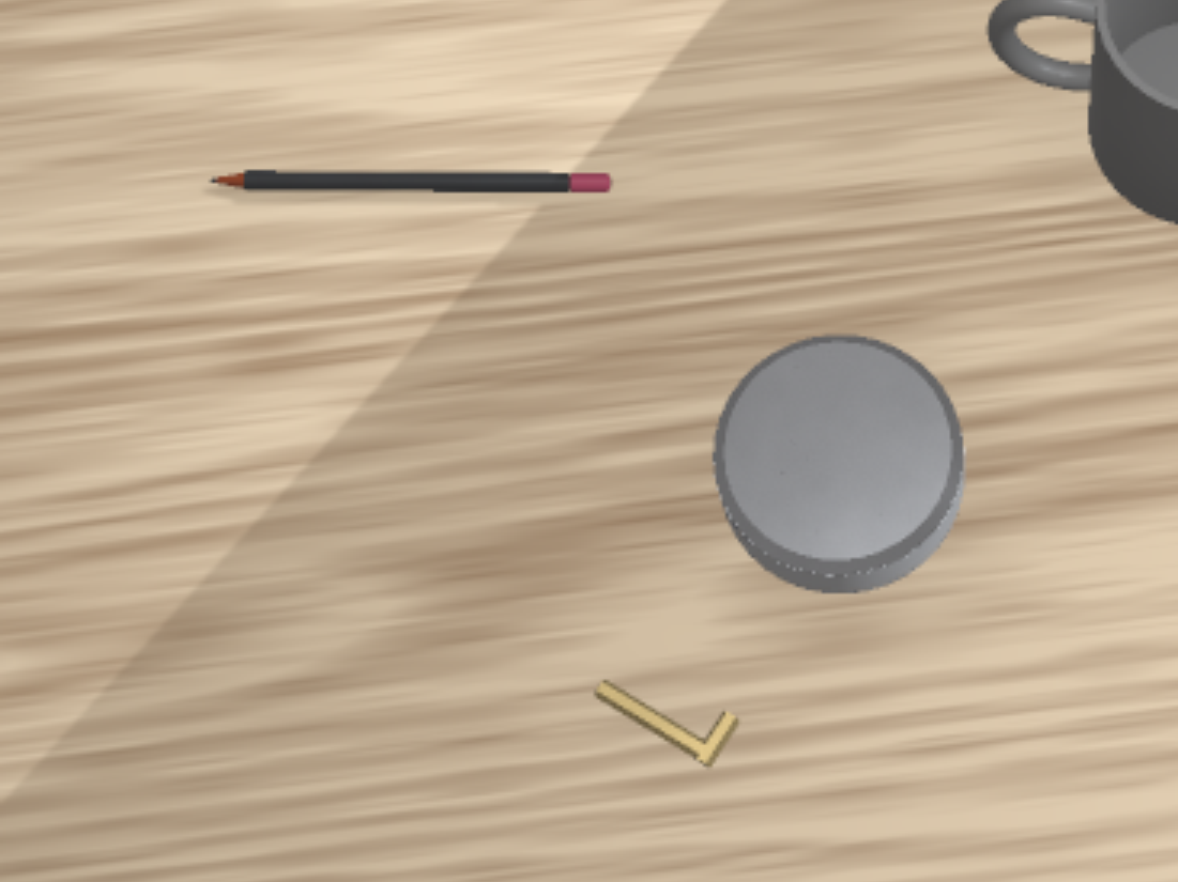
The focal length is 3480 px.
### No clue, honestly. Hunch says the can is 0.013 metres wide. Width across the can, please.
0.083 metres

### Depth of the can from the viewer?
Its depth is about 1.175 metres.

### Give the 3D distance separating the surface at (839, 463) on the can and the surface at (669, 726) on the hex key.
Estimated: 0.106 metres.

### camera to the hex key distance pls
Estimated at 1.178 metres.

